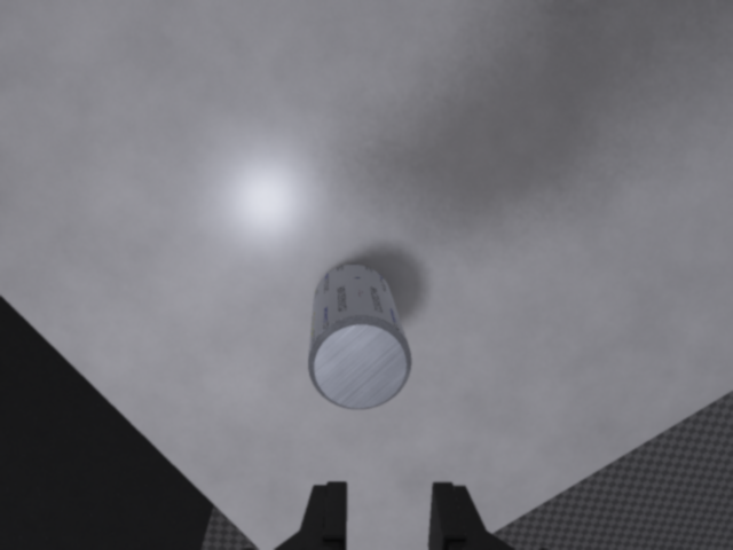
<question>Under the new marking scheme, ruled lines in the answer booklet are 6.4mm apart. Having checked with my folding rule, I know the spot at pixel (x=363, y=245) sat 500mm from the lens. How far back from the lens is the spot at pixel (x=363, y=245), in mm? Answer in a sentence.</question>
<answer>The camera is 500mm from the spot at pixel (x=363, y=245).</answer>
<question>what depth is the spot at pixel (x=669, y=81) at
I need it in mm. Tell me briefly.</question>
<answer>473mm.</answer>
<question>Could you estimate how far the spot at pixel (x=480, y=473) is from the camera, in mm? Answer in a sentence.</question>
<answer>The camera is 590mm from the spot at pixel (x=480, y=473).</answer>
